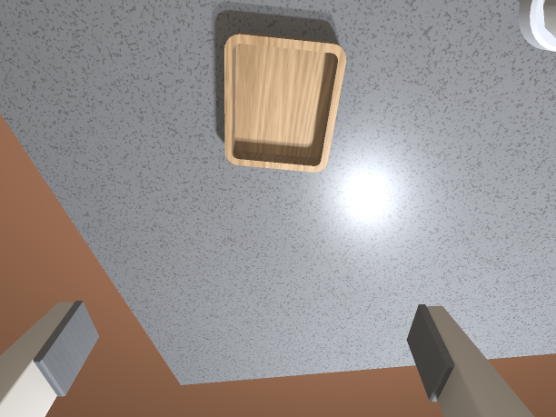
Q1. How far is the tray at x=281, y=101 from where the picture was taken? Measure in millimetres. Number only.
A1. 344

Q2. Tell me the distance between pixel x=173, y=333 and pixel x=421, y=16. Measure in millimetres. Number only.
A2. 587

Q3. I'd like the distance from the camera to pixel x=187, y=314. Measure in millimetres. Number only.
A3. 541

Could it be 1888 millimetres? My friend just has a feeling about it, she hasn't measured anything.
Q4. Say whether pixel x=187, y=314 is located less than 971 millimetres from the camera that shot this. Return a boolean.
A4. True

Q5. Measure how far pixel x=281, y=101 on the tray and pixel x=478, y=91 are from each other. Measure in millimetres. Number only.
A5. 209

